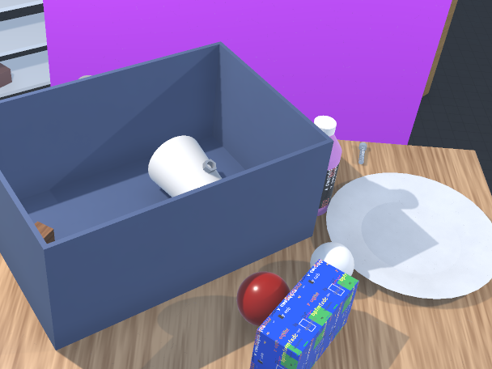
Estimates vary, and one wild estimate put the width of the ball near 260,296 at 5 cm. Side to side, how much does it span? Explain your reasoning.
Depth ≈ 87.4 cm
Edges: (242, 314), (276, 275)
Span in pixels = sqrt((276 - 242)^2 + (314 - 275)^2) = 52 px
Focal length ≈ 740 px
True span = depth * span in pixels / focal length = 87.4 * 52 / 740 = 6.1 cm
